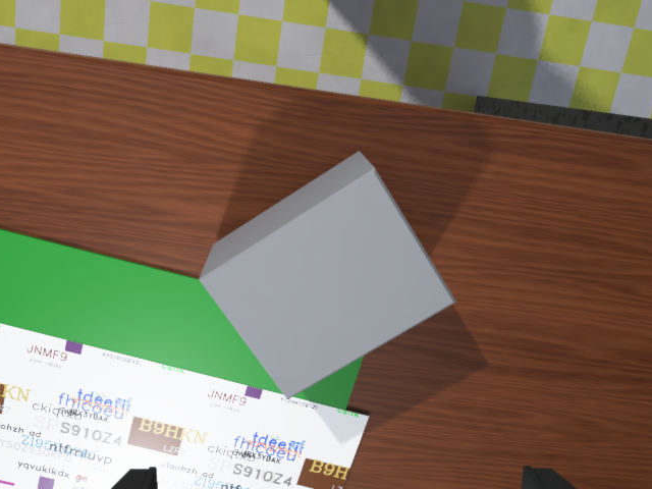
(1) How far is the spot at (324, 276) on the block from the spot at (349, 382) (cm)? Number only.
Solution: 8.2
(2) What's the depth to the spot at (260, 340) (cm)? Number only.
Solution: 21
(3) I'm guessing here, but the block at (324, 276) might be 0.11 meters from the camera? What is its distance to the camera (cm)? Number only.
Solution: 20.5
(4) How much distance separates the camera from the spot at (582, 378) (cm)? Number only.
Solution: 27.6
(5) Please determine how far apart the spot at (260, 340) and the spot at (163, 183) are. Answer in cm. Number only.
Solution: 7.8
